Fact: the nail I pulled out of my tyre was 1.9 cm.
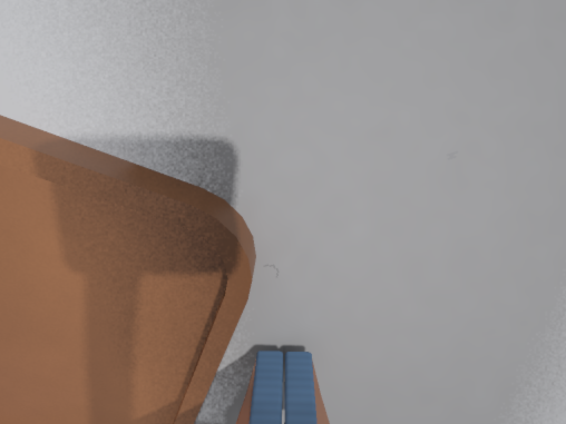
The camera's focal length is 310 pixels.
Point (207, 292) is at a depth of 10 cm.
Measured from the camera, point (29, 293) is 10 cm away.
